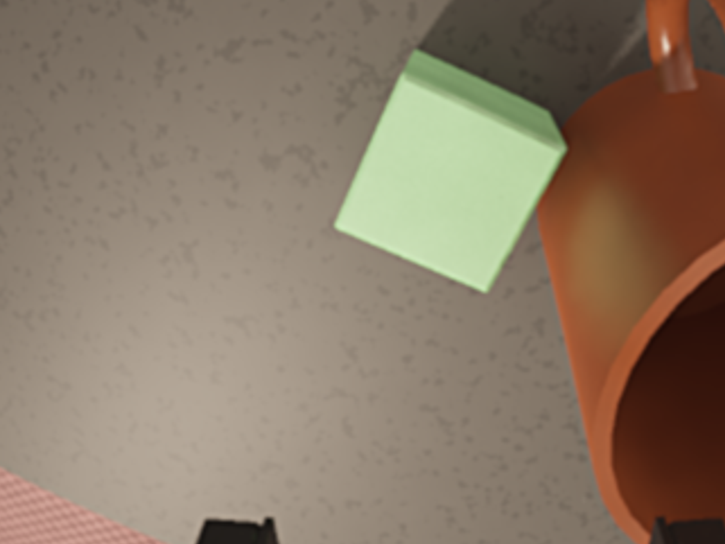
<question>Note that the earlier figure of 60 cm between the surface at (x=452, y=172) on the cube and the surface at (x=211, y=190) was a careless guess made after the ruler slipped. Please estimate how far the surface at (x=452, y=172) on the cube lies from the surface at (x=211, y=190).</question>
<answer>roughly 8.5 cm</answer>
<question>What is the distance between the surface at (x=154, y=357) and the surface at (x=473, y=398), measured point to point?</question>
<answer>roughly 11 cm</answer>
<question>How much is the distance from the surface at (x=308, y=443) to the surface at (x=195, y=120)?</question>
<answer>roughly 11.8 cm</answer>
